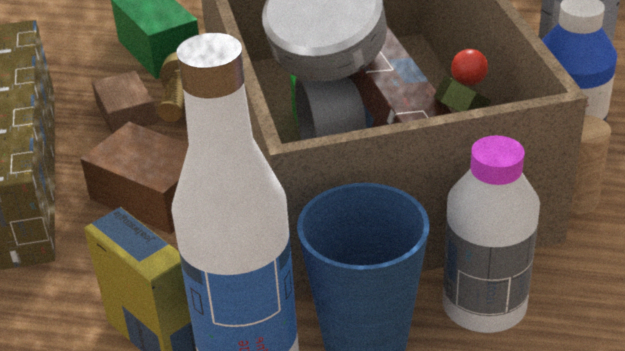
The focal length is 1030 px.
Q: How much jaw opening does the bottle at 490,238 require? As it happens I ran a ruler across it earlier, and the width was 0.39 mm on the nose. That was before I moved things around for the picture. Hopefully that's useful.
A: About 53 mm, going by the photo. Is 0.39 mm a typo?
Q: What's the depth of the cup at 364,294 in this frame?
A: 572 mm
